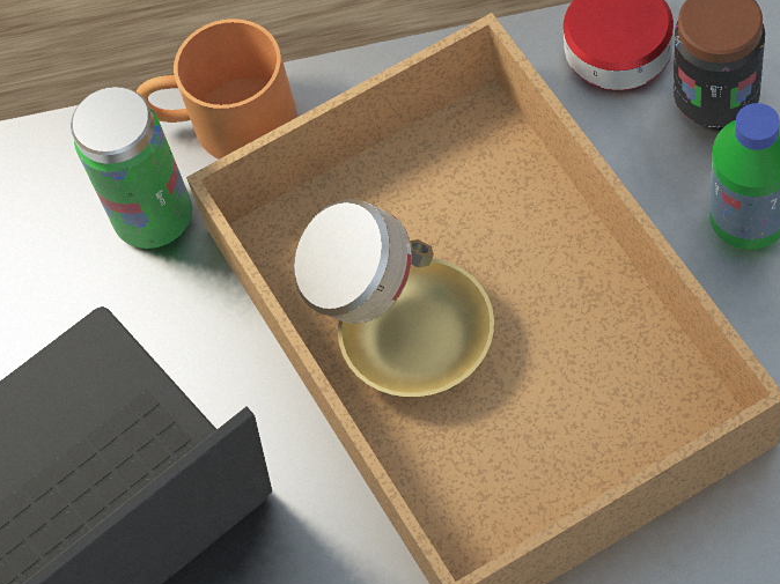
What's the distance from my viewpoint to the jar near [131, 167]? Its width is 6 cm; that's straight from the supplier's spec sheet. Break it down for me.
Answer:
Actual size ≈ 6.0 cm (as stated)
Edge pixels: (93, 185), (170, 148)
Apparent size = √((170 − 93)² + (185 − 148)²) = 85 px
Focal length ≈ 1940 px
Distance from the camera = focal length × actual size / apparent size = 1940 × 6.0 / 85 = 136.9 cm
